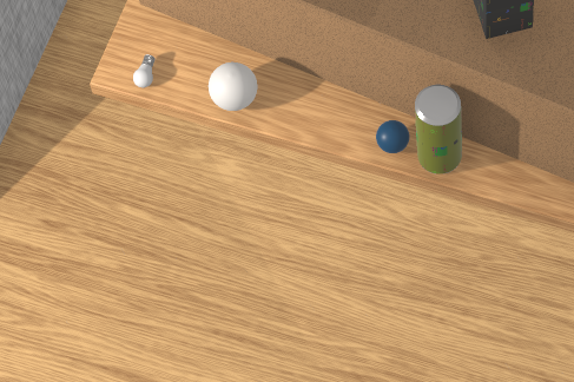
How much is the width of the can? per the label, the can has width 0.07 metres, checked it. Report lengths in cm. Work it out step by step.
True size ≈ 7.0 cm (given)
So the width is 7.0 cm.
